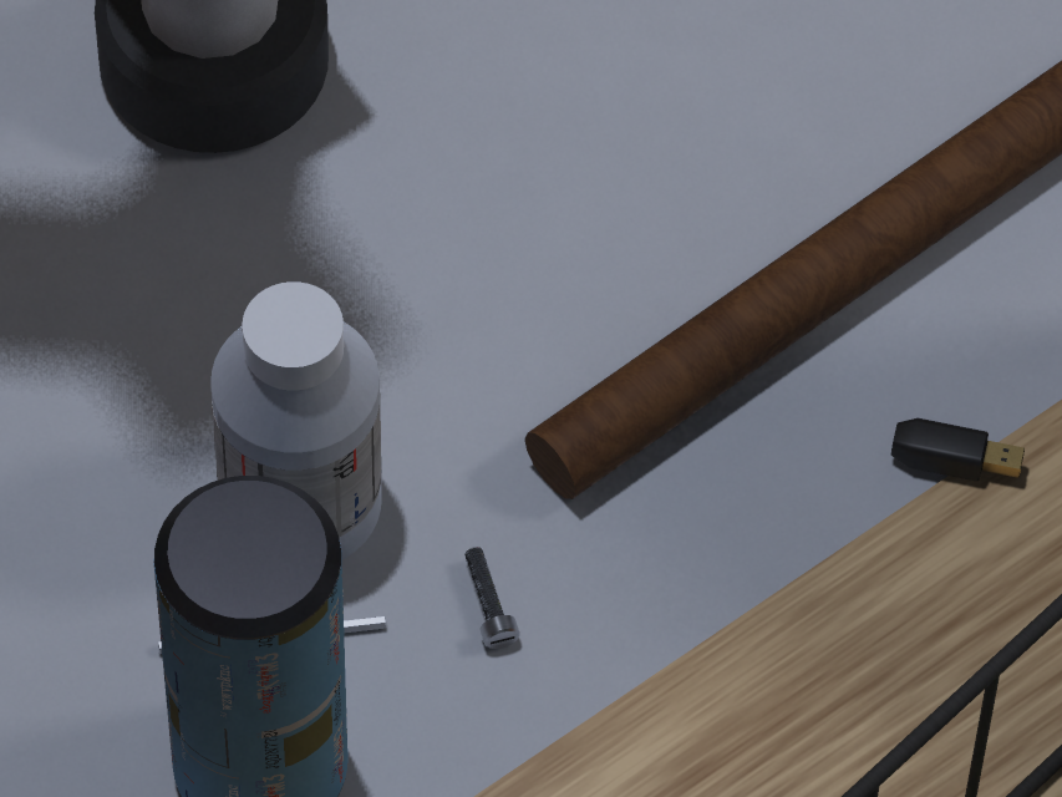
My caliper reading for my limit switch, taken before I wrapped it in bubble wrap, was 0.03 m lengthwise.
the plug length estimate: 0.04 m
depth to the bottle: 1.59 m
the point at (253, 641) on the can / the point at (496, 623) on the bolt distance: 0.15 m
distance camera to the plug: 1.66 m
